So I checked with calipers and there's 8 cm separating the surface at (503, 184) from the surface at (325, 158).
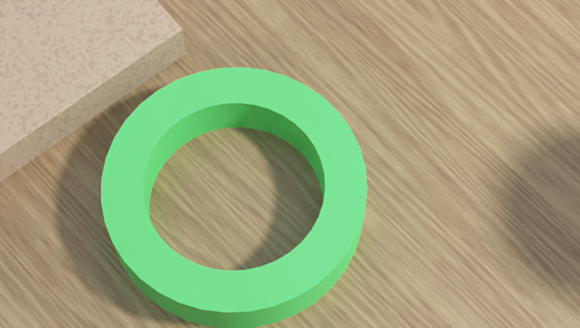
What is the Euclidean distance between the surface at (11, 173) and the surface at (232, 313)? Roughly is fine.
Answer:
roughly 12 cm
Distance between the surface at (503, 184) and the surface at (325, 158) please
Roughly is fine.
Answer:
8 cm
